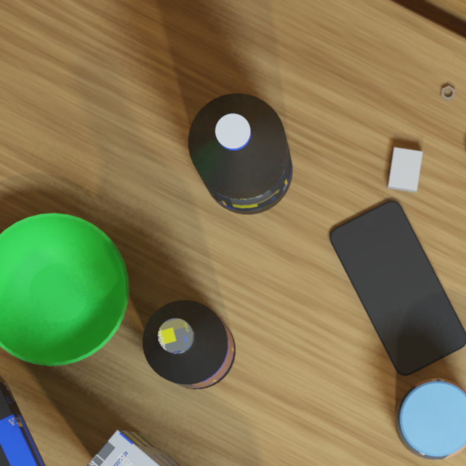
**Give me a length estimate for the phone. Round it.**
16 cm.

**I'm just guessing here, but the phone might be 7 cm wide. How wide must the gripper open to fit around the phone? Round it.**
8 cm.

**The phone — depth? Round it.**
261 cm.

